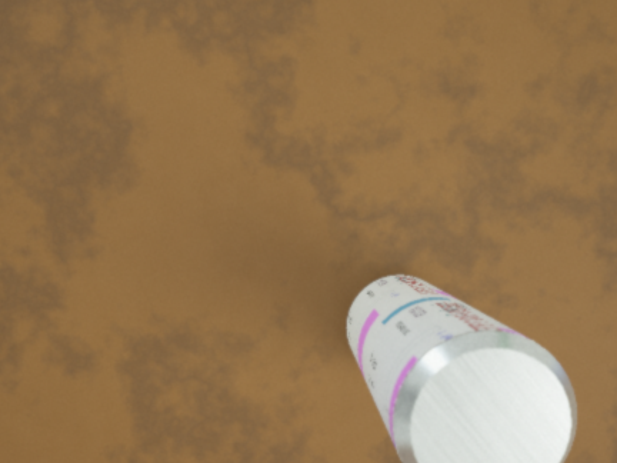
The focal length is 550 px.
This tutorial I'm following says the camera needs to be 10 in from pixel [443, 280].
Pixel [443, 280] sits 11 in from the camera.
